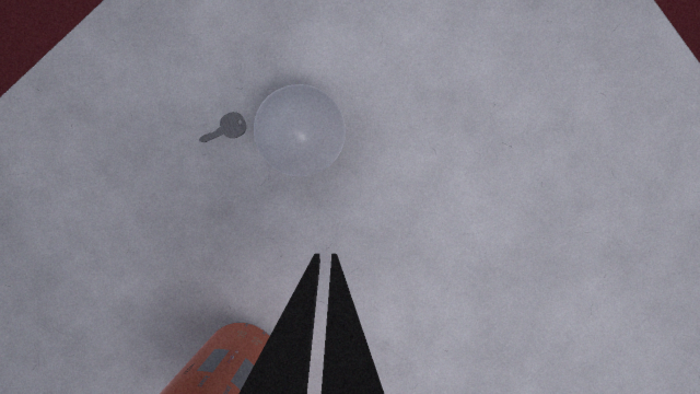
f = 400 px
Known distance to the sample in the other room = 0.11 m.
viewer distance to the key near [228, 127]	0.326 m.
